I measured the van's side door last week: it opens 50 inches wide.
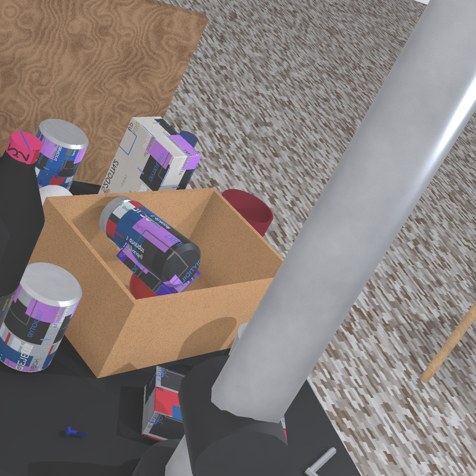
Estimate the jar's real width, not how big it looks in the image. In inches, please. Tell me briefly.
It measures about 2.3 inches.
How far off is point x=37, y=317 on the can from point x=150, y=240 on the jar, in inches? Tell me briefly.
7.6 inches
